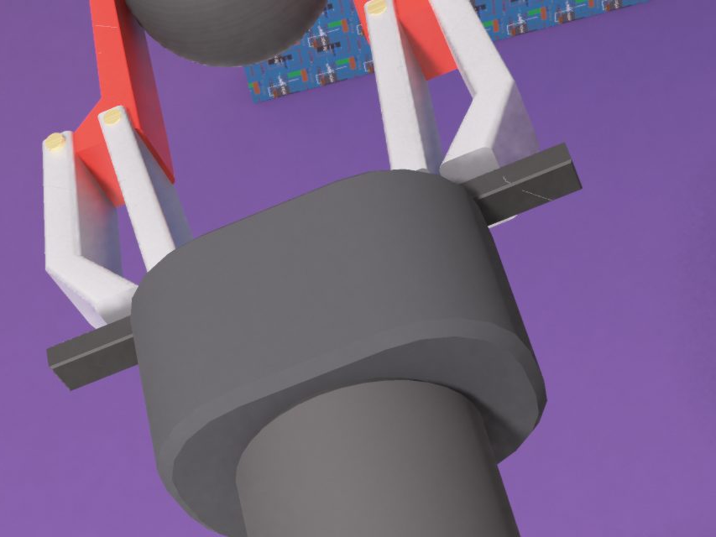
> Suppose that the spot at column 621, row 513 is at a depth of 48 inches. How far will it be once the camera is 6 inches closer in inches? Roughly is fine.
42
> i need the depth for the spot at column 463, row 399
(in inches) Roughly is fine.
10
